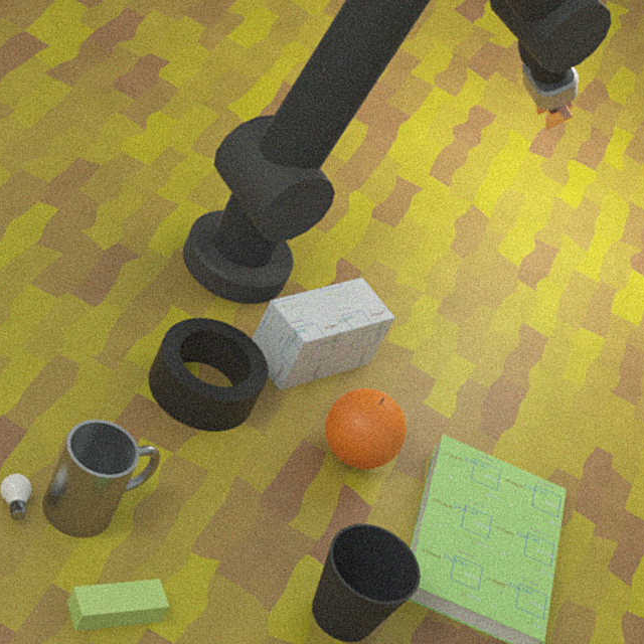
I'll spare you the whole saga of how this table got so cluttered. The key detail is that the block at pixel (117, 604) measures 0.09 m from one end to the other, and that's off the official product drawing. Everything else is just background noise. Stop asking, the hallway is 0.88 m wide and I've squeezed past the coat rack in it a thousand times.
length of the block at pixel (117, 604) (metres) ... 0.09
